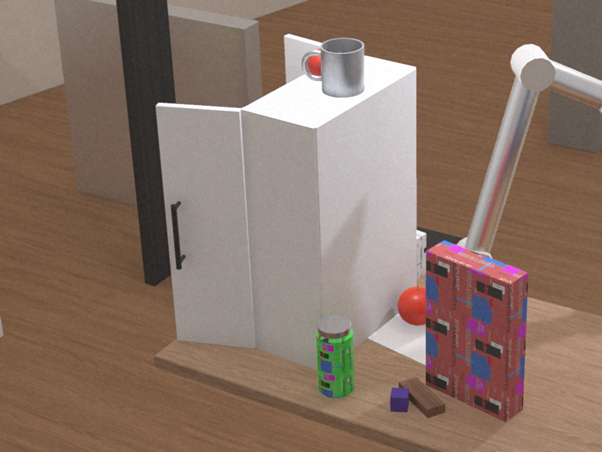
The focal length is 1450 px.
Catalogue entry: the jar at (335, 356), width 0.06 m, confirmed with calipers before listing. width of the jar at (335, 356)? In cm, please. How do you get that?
True span = 6.0 cm (as stated)
So the width is 6.0 cm.
